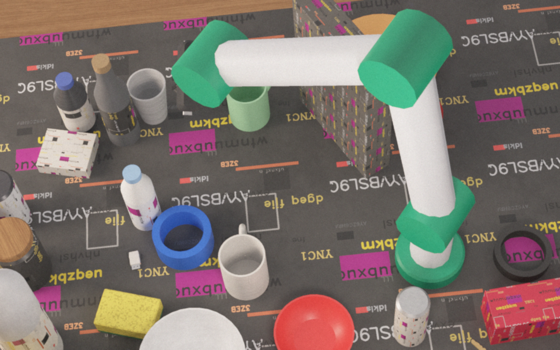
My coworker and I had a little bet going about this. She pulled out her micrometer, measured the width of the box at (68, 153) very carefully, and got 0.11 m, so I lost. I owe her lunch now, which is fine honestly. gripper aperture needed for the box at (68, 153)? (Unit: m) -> 0.11 m.
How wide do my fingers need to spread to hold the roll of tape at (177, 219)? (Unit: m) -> 0.11 m.
